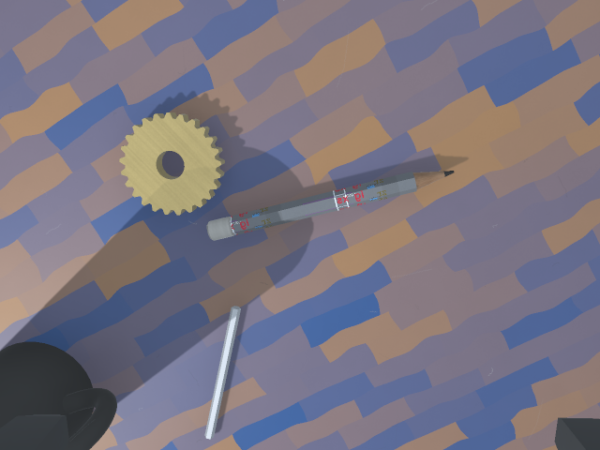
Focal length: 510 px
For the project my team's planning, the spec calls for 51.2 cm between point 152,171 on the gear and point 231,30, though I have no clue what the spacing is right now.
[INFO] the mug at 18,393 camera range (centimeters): 25.6
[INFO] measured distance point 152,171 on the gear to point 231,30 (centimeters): 8
